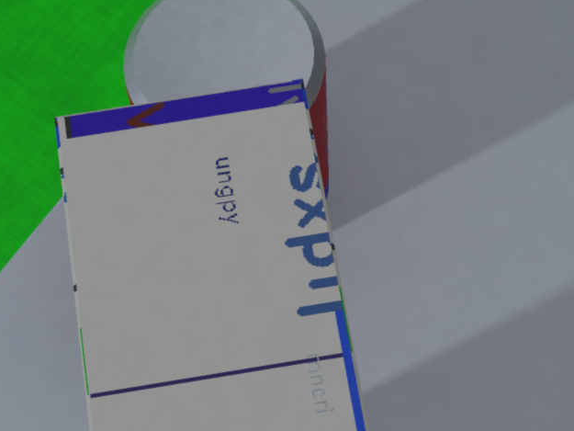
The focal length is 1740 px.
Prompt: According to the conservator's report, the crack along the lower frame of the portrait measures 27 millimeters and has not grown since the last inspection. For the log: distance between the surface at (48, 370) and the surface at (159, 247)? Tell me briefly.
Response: Straight line: 324 millimeters.

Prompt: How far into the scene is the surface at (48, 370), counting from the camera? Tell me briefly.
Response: Somewhere near 699 millimeters.

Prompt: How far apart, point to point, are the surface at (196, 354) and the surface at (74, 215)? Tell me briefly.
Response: About 44 millimeters apart.

